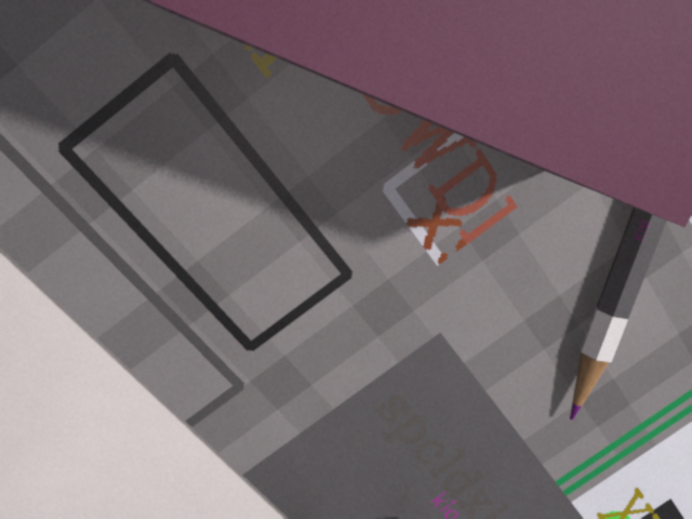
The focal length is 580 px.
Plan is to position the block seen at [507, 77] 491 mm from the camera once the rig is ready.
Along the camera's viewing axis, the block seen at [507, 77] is 91 mm out.
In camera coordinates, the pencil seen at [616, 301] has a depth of 160 mm.
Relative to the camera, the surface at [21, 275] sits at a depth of 147 mm.
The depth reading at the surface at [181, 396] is 161 mm.
